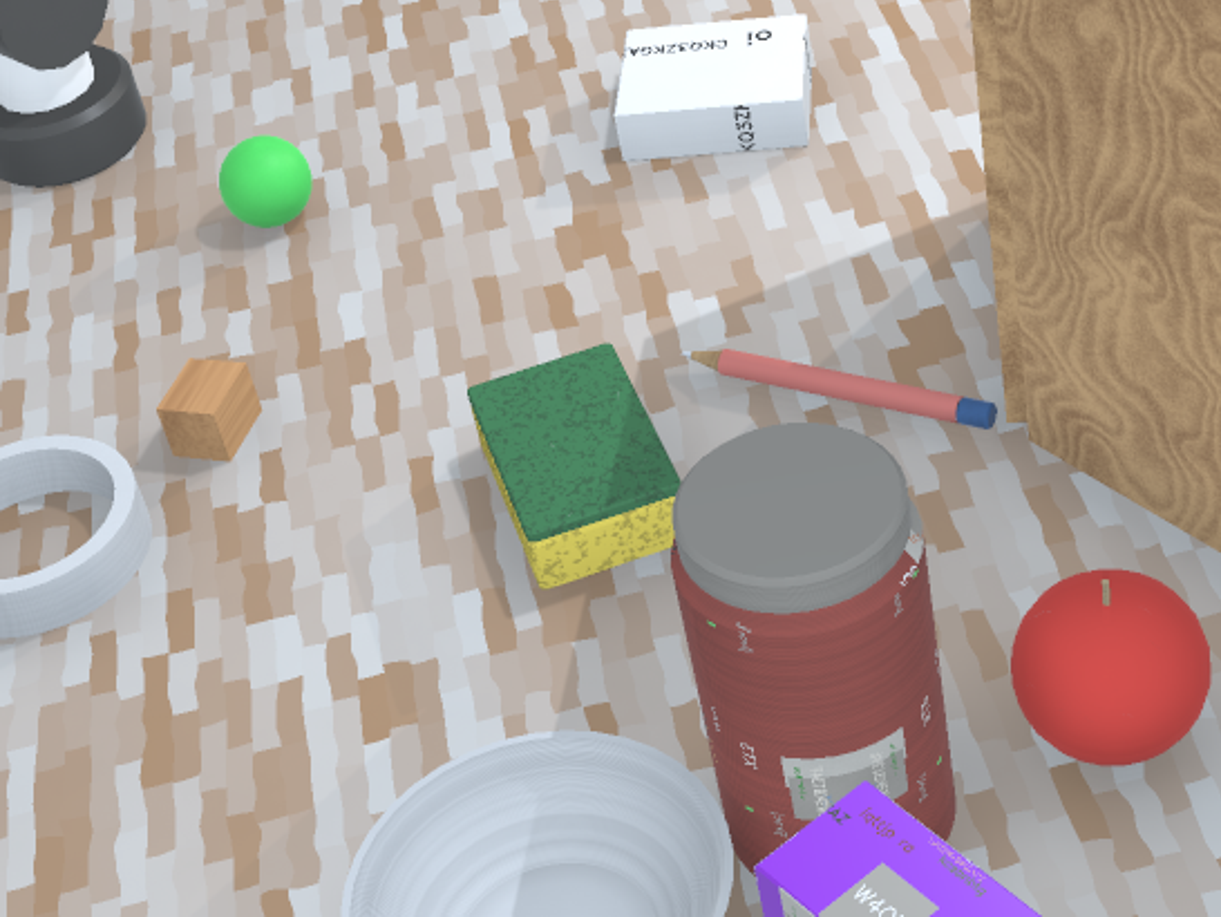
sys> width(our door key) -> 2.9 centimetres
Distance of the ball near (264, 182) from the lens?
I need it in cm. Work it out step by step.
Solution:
Actual size: about 4.2 cm
Edges: (220, 182), (311, 182)
Size in pixels = 311 - 220 = 91 px
Focal length: about 2510 px
Distance from the camera = focal length * actual size / size in pixels = 2510 * 4.2 / 91 = 115.8 cm
